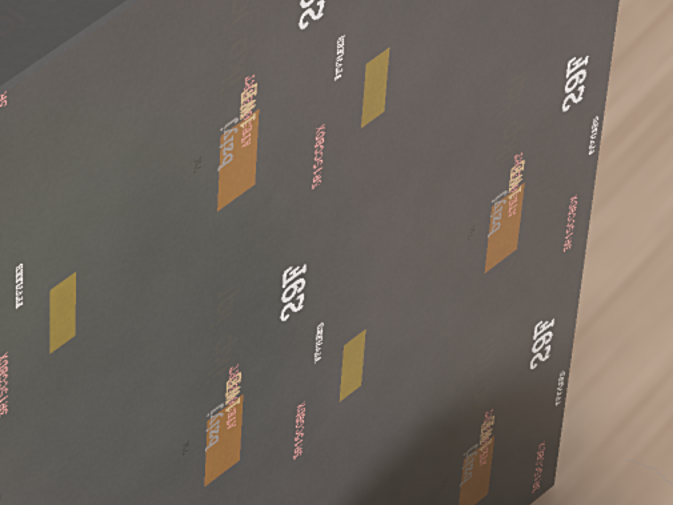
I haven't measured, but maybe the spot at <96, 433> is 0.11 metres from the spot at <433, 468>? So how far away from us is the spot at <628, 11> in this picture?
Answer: The camera is 1.016 metres from the spot at <628, 11>.
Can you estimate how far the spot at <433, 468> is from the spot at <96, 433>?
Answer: Around 0.122 metres.
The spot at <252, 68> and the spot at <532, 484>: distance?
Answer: Roughly 0.198 metres in a straight line.
